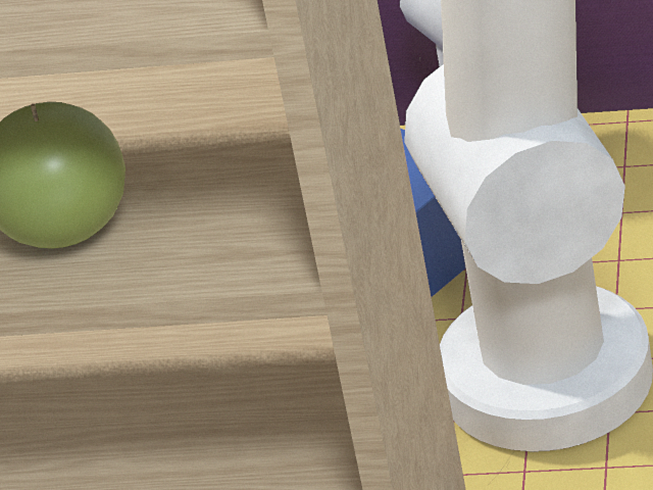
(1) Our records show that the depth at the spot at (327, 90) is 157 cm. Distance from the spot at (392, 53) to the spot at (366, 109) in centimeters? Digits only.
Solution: 54
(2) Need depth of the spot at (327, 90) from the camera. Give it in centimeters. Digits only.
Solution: 157
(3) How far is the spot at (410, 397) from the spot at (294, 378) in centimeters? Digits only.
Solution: 7
